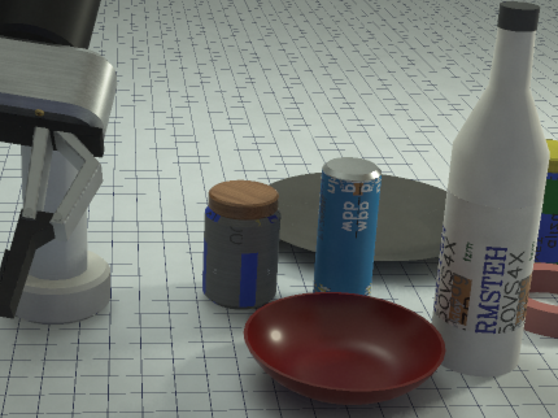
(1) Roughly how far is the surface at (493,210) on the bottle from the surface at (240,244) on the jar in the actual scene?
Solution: About 9.1 in.
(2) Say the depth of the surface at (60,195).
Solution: About 36.4 in.
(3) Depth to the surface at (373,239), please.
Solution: About 38.9 in.
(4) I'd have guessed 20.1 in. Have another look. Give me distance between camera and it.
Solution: About 38.9 in.
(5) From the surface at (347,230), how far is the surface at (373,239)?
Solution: About 1.2 in.
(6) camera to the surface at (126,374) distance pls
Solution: About 34.7 in.
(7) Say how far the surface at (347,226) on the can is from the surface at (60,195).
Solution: About 9.9 in.
